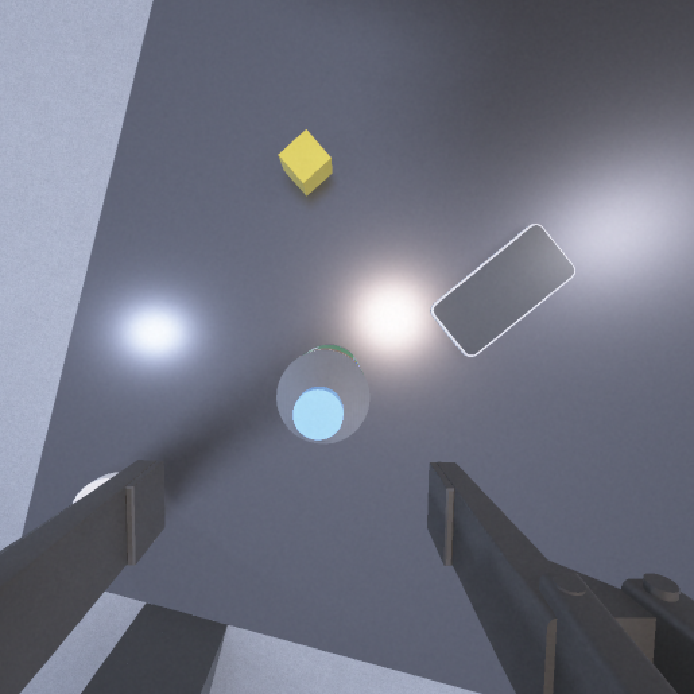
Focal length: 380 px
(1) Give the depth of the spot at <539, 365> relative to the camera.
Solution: 415 millimeters
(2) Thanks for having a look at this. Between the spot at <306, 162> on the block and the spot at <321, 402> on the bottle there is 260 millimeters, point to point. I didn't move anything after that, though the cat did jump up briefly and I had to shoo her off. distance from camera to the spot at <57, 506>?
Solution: 423 millimeters
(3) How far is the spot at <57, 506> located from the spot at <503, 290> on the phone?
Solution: 548 millimeters
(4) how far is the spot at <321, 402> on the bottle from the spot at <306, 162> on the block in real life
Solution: 260 millimeters
